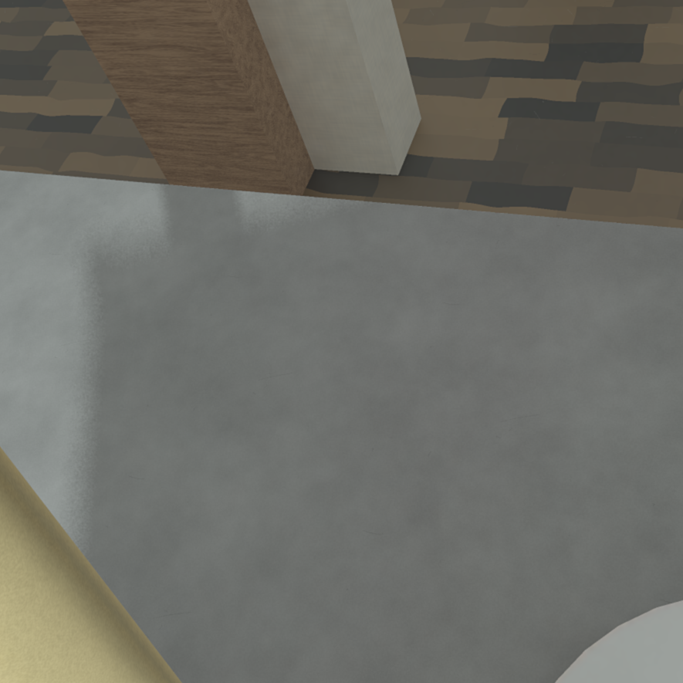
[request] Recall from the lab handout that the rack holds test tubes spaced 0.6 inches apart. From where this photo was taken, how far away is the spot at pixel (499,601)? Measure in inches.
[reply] 18.1
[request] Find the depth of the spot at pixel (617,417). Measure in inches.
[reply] 19.6
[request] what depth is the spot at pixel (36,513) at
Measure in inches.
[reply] 6.1
